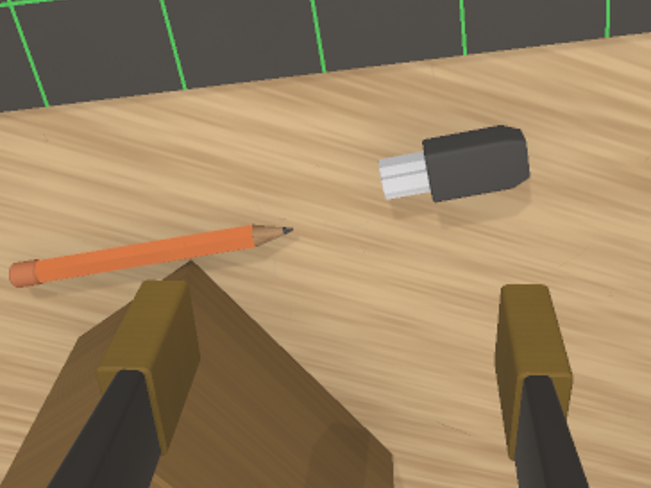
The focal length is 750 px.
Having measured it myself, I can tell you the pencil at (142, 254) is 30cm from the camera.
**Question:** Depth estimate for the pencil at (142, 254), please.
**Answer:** 30cm

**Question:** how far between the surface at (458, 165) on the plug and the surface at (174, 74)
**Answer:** 10.6cm

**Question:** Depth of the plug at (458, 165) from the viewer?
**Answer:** 26.6cm

